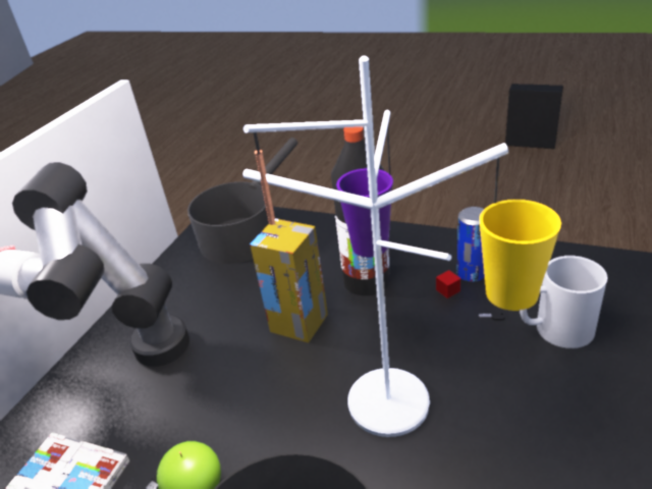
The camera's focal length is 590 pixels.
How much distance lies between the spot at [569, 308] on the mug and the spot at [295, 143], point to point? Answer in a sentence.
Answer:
As the crow flies, the spot at [569, 308] on the mug to the spot at [295, 143] is 724mm.
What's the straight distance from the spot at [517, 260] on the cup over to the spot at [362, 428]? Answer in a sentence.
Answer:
The segment joining the spot at [517, 260] on the cup and the spot at [362, 428] has a length of 353mm.
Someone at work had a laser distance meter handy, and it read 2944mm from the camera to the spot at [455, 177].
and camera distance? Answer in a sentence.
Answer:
In camera coordinates, the spot at [455, 177] has a depth of 2944mm.
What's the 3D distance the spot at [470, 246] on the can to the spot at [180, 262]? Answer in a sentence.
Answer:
In the real scene, the spot at [470, 246] on the can and the spot at [180, 262] are separated by 581mm, point to point.
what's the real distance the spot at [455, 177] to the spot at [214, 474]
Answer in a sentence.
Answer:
The direct distance between the spot at [455, 177] and the spot at [214, 474] works out to 2426mm.
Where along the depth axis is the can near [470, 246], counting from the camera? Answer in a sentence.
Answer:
The distance from the camera to the can near [470, 246] is 1003mm.
